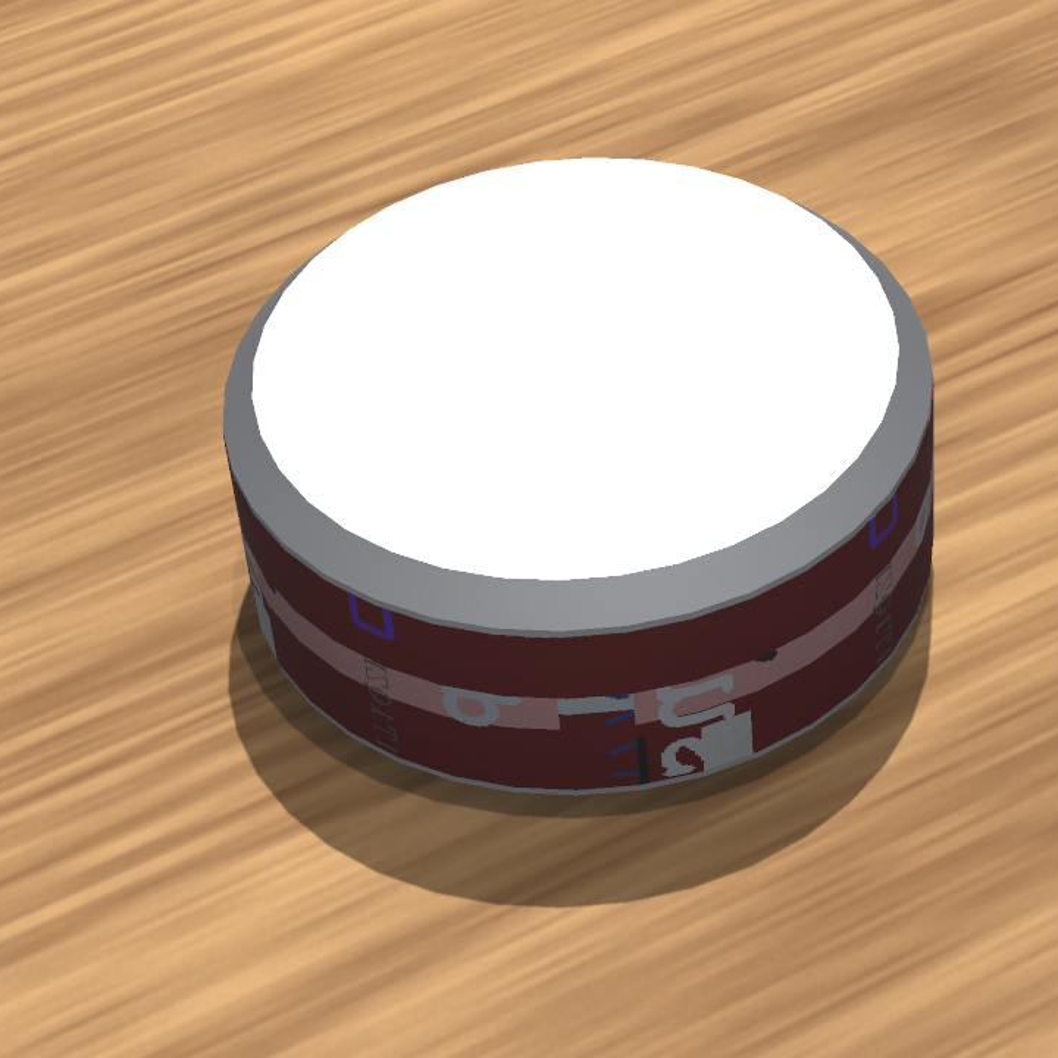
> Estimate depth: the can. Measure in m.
0.407 meters.
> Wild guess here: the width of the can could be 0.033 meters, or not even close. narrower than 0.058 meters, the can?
No.
